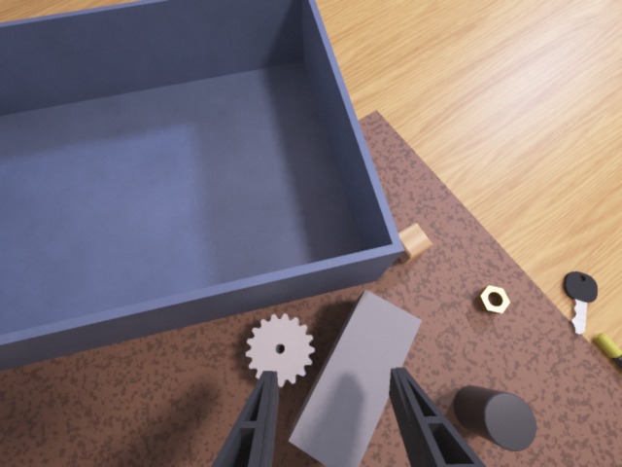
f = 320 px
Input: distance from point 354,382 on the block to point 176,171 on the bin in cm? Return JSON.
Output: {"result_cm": 19.9}
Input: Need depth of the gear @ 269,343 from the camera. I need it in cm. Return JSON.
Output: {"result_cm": 18.7}
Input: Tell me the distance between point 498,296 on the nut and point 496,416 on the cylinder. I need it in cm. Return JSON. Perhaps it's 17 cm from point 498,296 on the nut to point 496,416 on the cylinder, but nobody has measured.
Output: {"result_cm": 8}
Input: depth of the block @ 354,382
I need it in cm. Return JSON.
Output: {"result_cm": 16.4}
